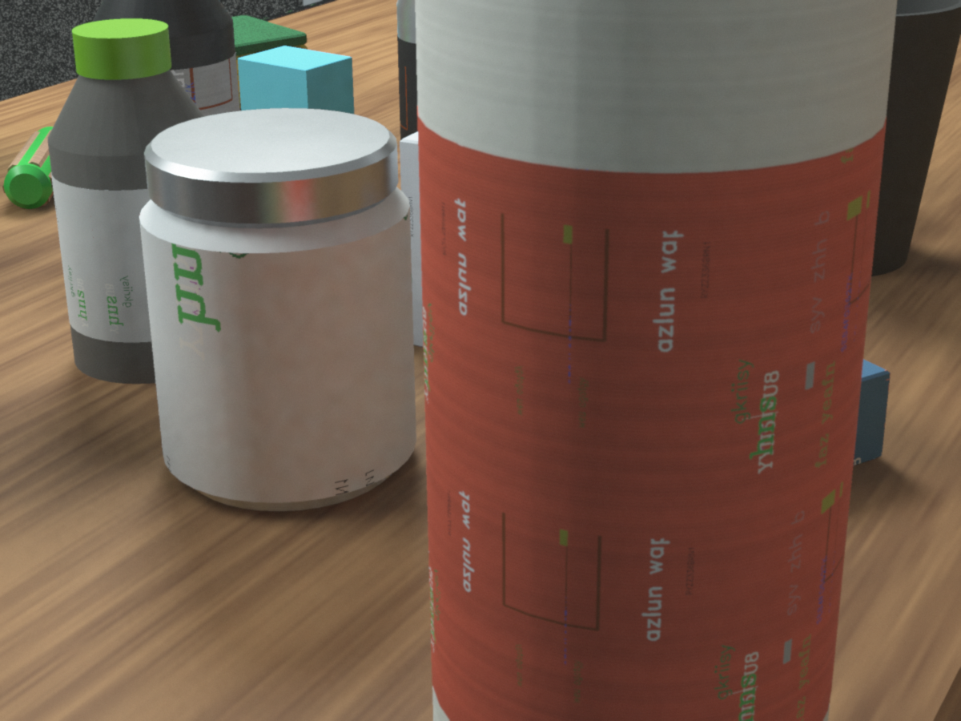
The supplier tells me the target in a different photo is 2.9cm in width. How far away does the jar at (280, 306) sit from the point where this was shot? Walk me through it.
Actual size ≈ 7.2 cm
Edges: (149, 314), (411, 305)
Size in the image = sqrt((411 - 149)^2 + (314 - 305)^2) = 262 px
Focal length ≈ 1580 px
Depth = focal length * actual size / size in the image = 1580 * 7.2 / 262 = 43.4 cm
